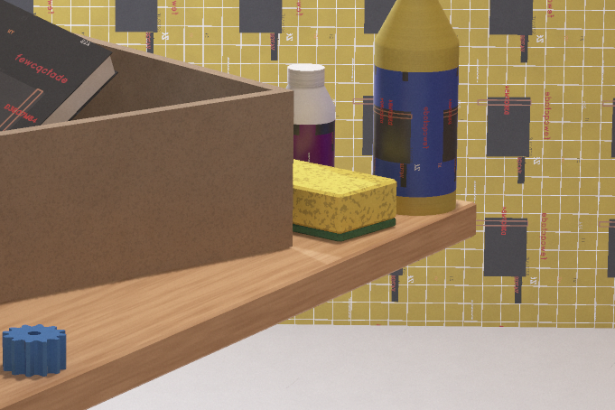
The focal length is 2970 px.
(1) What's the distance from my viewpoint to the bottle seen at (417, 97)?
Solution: The distance between the lens and the bottle seen at (417, 97) is 2.31 meters.
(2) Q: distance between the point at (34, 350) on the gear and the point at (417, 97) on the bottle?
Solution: Straight-line distance, the point at (34, 350) on the gear to the point at (417, 97) on the bottle: 0.51 meters.
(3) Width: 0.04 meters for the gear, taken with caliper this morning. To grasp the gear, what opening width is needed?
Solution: For the gear, the width is 0.04 meters.
